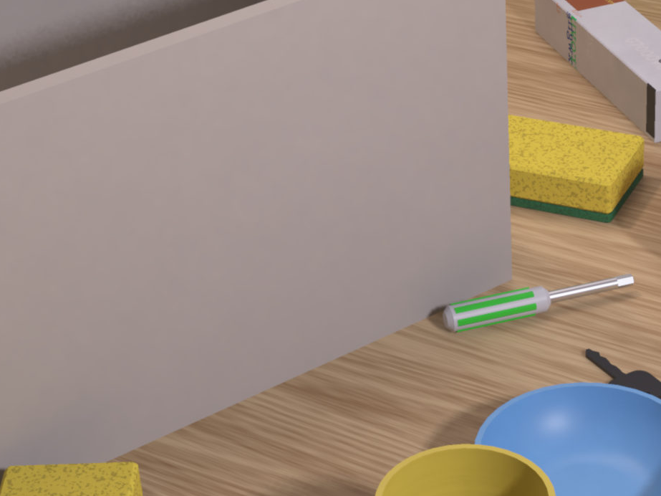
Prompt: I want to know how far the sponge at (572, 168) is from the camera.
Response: 116.9 cm

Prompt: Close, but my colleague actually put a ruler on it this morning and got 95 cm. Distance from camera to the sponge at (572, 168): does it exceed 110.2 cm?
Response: no

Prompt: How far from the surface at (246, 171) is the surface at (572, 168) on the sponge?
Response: 22.4 cm

